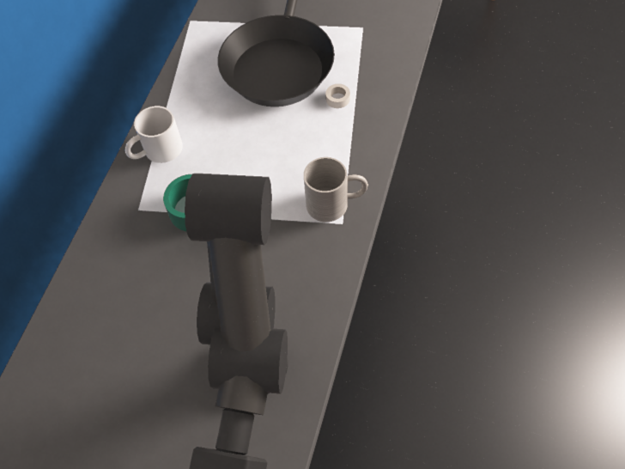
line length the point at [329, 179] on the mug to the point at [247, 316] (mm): 459
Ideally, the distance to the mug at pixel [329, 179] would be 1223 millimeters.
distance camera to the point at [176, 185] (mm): 1287
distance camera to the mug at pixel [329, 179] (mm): 1294
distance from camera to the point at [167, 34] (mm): 2175
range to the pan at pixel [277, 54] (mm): 1502
